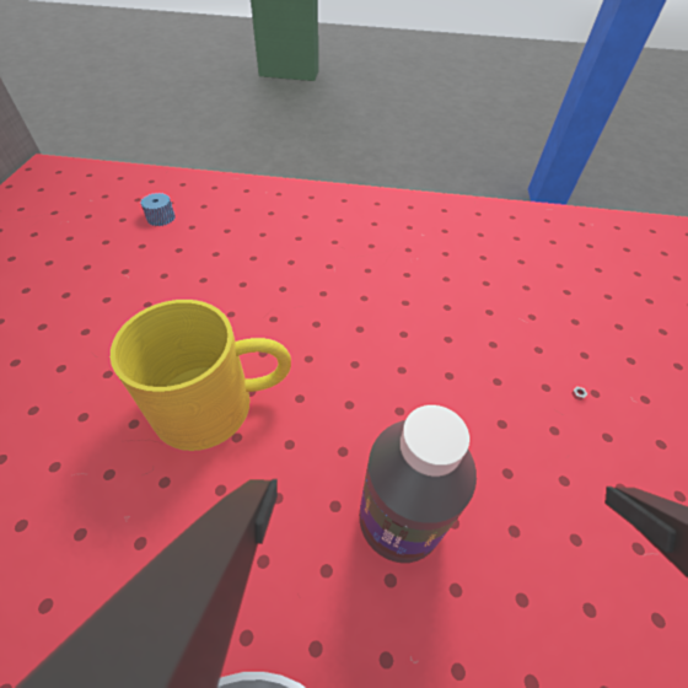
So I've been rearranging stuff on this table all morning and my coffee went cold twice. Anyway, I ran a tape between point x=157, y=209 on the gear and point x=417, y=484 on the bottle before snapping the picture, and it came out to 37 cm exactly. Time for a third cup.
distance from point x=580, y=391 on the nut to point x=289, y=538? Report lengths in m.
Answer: 0.233
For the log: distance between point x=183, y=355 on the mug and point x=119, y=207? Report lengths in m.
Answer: 0.241
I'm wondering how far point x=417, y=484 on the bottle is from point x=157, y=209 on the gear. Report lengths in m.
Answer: 0.37
